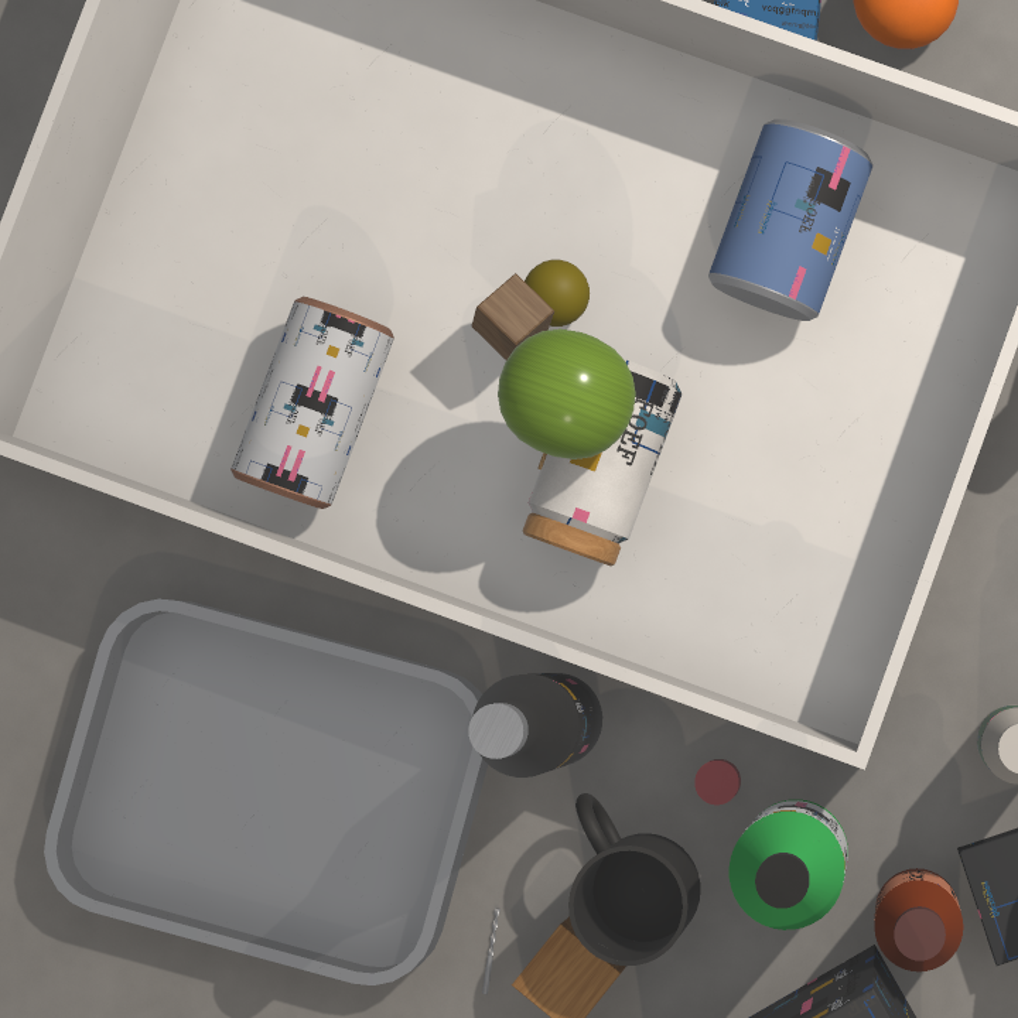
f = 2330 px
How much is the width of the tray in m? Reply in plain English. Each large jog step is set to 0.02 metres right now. The span of the tray from edge to edge is 0.26 metres.
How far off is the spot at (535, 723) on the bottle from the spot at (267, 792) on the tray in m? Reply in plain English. Measured in 3D, the distance from the spot at (267, 792) on the tray to the spot at (535, 723) on the bottle is 0.28 metres.
